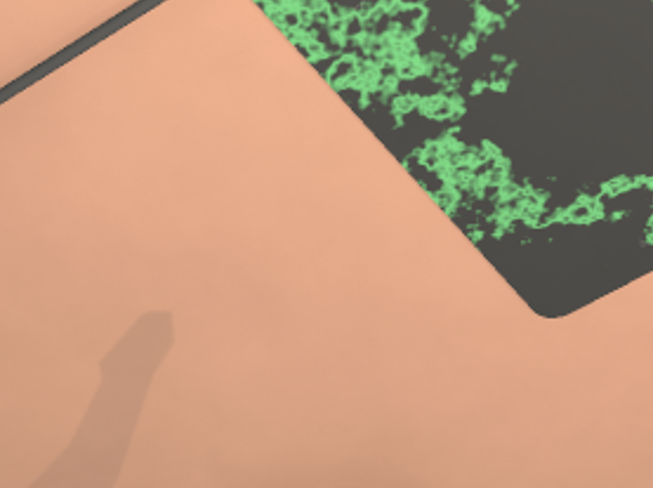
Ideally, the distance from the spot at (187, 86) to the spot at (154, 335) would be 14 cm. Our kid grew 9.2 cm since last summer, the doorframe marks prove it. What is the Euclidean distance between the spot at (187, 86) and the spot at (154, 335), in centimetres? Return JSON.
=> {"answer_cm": 12.4}
